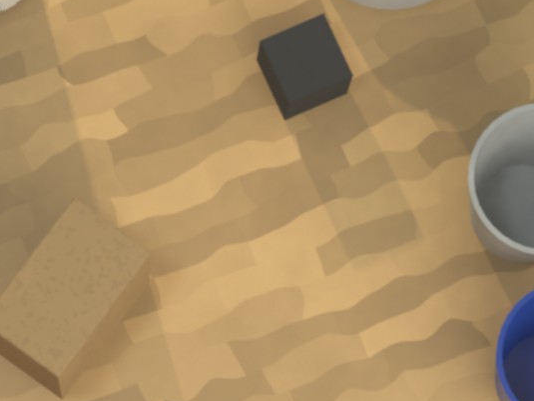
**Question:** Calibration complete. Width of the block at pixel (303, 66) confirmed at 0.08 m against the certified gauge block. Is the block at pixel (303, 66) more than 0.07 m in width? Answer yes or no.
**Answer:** Yes.

